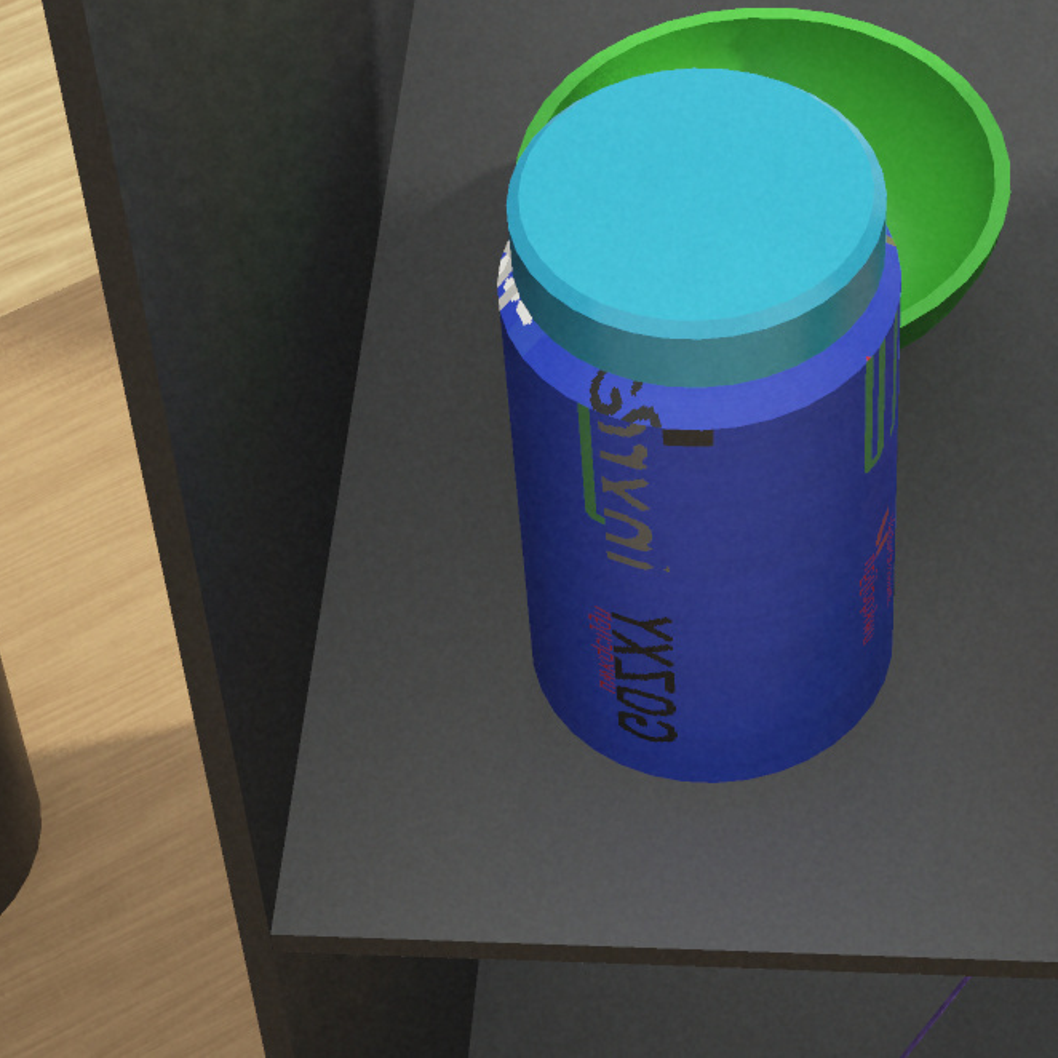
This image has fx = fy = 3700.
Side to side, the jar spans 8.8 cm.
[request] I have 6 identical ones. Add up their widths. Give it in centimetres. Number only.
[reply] 52.8
